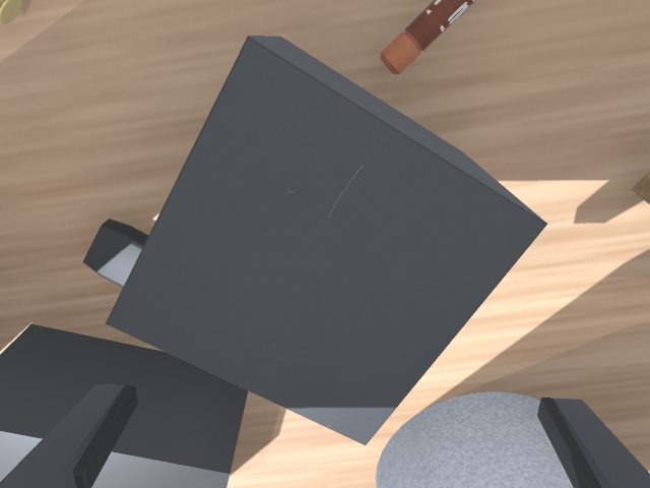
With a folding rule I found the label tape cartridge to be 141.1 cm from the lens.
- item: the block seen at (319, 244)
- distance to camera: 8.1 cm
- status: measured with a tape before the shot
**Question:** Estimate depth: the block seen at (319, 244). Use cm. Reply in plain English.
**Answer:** Relative to the camera, the block seen at (319, 244) sits at a depth of 8.1 cm.

